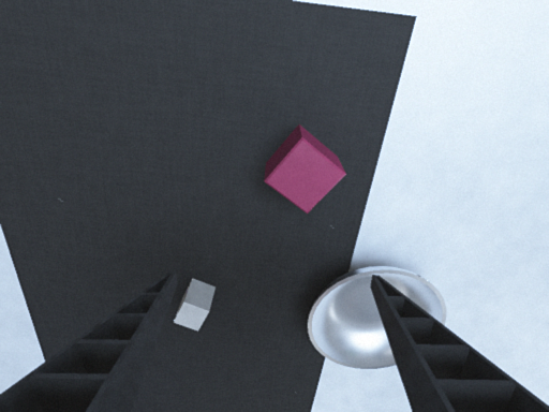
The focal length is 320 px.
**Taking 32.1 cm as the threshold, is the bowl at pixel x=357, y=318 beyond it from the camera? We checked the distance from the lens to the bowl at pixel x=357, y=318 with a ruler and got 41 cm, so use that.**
Yes.

